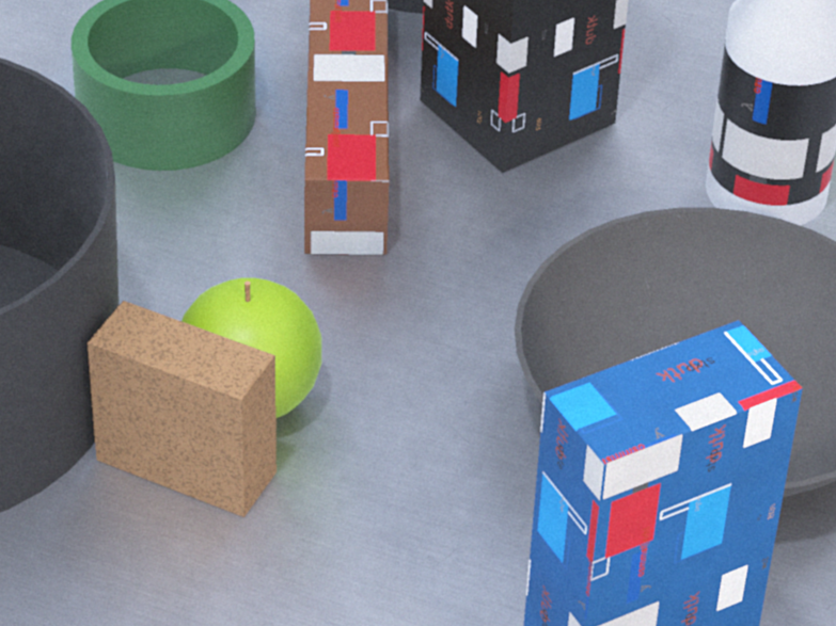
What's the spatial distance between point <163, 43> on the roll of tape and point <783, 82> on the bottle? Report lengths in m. 0.329 meters
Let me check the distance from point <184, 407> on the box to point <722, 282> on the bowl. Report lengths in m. 0.276 meters
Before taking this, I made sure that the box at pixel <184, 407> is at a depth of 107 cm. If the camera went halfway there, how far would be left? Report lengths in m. 0.535 meters
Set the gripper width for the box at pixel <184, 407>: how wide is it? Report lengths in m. 0.085 meters
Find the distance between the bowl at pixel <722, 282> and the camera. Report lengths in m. 1.183 meters
